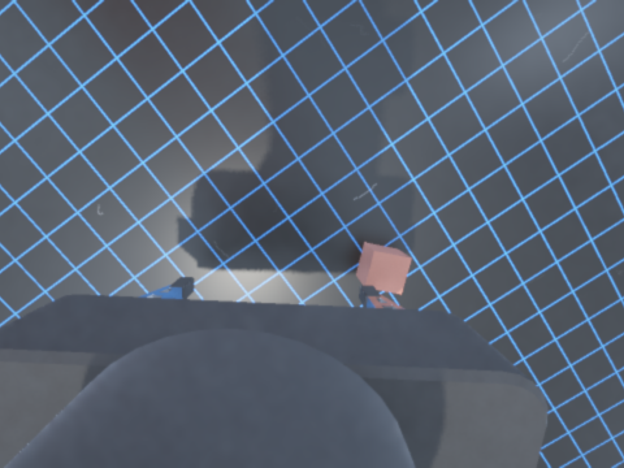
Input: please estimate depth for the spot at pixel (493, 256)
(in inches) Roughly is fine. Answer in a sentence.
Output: The depth of the spot at pixel (493, 256) is 8 in.
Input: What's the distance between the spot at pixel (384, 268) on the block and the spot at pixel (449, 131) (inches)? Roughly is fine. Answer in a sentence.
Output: The direct distance between the spot at pixel (384, 268) on the block and the spot at pixel (449, 131) works out to 4 in.
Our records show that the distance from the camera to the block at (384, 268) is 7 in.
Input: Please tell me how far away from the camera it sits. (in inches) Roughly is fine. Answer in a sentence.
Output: Along the camera's viewing axis, the block at (384, 268) is 7 in out.
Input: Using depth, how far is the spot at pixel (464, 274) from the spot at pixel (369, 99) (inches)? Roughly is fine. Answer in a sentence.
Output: Measured in 3D, the distance from the spot at pixel (464, 274) to the spot at pixel (369, 99) is 5 in.
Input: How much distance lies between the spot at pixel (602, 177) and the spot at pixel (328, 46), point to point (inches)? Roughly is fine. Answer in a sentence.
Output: Measured point to point, the spot at pixel (602, 177) and the spot at pixel (328, 46) are 8 in apart.
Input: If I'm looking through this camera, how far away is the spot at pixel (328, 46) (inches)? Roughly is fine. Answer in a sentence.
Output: The distance between the lens and the spot at pixel (328, 46) is 7 in.
